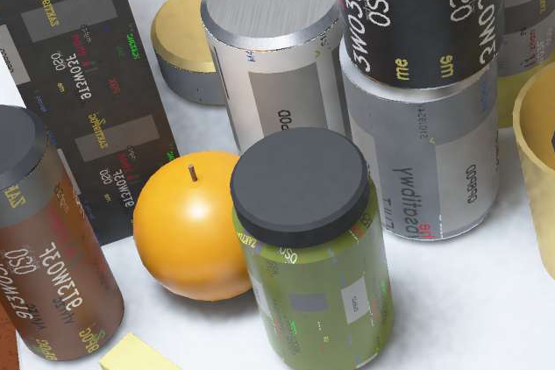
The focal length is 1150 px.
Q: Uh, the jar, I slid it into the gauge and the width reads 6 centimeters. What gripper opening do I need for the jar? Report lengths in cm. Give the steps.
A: True size = 6.0 cm (from the question)
There's nothing to calculate: the width is 6.0 cm.
